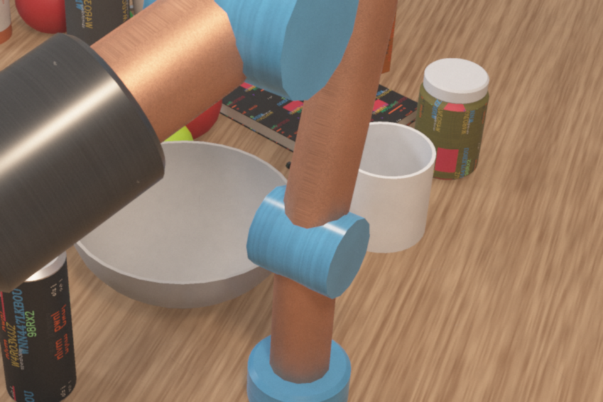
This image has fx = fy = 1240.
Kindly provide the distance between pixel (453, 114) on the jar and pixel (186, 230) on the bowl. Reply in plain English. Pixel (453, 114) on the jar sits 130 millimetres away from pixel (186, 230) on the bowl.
No need to estimate: it's 130 millimetres.

